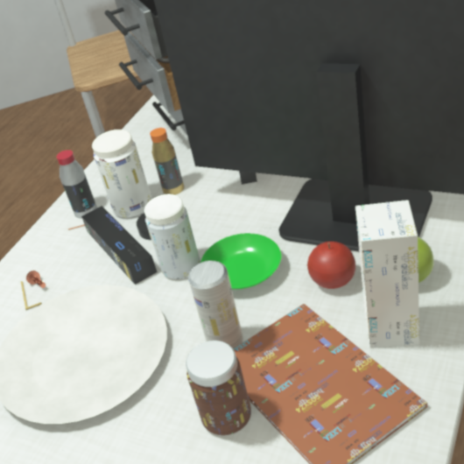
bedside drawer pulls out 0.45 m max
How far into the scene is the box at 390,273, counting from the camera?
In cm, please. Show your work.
Actual size ≈ 6.7 cm
Opposite edges: (361, 276), (418, 272)
Size in pixels = √((418 − 361)² + (276 − 272)²) = 57 px
Focal length ≈ 700 px
Depth = focal length × actual size / size in pixels = 700 × 6.7 / 57 = 82.3 cm
